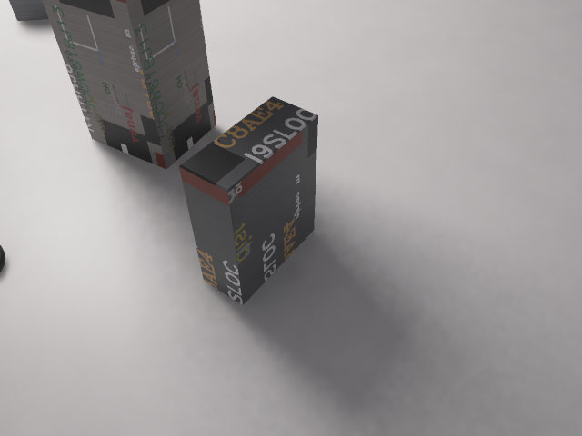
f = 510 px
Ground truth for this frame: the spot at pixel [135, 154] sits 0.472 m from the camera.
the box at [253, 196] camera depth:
0.307 m
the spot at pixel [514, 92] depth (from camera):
0.546 m
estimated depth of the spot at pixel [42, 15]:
0.665 m
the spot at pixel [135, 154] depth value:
0.472 m
